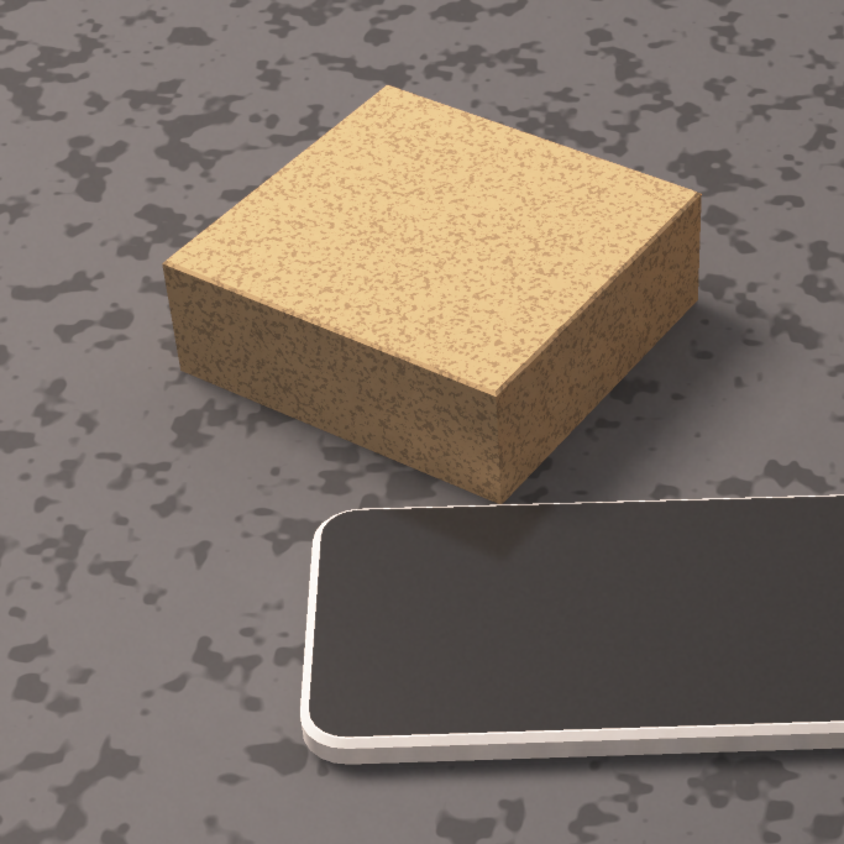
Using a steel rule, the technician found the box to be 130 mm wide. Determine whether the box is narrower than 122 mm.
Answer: no
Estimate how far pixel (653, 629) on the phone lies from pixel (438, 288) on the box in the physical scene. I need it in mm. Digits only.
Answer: 128
